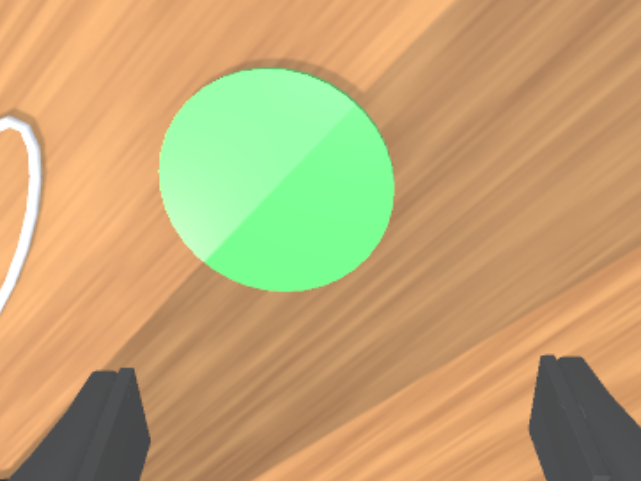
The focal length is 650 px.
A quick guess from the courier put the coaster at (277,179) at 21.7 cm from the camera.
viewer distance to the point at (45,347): 31.3 cm.
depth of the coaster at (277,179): 25.6 cm.
